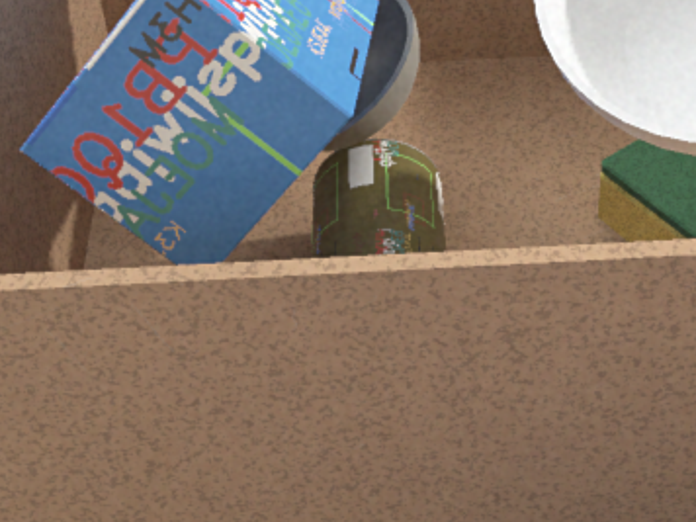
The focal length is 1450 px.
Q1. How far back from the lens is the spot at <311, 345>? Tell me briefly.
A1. About 39.7 cm from the camera.

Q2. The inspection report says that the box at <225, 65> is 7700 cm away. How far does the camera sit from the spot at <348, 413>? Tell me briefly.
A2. Roughly 41.9 cm from the viewpoint.

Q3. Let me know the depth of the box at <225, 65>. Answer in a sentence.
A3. That 7700 cm doesn't fit this picture. I'd estimate 39.6 cm.

